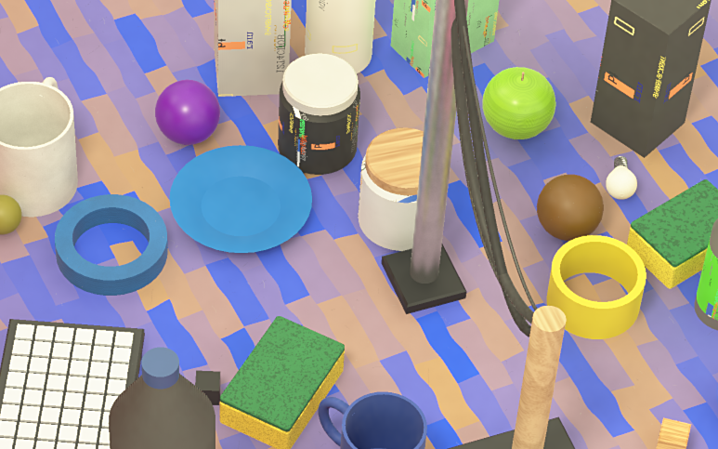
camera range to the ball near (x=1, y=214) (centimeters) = 240
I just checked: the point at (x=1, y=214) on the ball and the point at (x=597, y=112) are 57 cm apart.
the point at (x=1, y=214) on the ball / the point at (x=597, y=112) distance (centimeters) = 57
